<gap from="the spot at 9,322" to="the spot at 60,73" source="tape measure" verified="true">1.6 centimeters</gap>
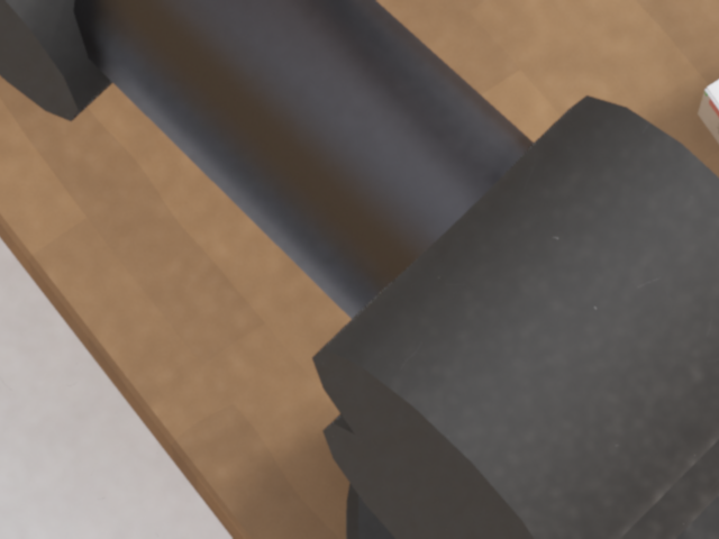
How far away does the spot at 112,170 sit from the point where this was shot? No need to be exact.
Approximately 138 centimeters.
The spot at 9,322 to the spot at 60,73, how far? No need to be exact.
It looks closer to 82 centimeters, so I'd double-check that 1.6 centimeters.
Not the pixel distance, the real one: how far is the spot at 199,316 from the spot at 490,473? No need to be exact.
I'd say 32 centimeters.
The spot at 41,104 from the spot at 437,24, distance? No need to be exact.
My estimate is 18 centimeters.
